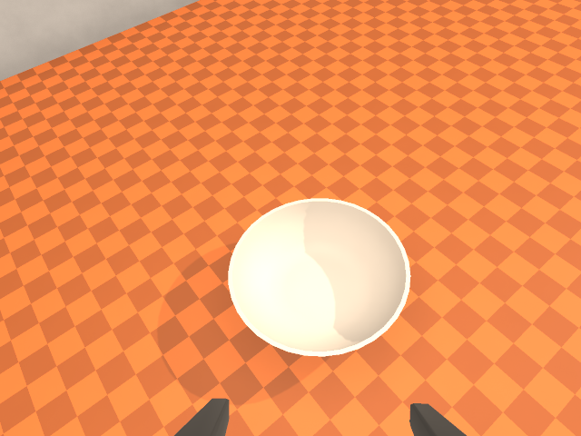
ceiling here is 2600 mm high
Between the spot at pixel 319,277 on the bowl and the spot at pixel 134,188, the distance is 210 mm.
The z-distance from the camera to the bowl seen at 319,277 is 327 mm.
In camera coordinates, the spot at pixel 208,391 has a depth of 283 mm.
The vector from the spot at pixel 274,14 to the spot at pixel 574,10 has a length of 409 mm.
